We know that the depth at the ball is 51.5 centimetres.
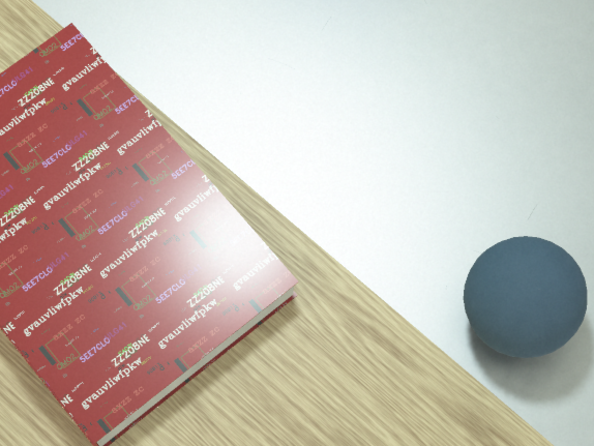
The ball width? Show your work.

Distance from the camera ≈ 51.5 cm (from the question)
Edges: (464, 296), (587, 296)
Size in pixels = 587 - 464 = 123 px
Focal length ≈ 1310 px
Physical size = distance from the camera · size in pixels / focal length = 51.5 · 123 / 1310 = 4.8 cm
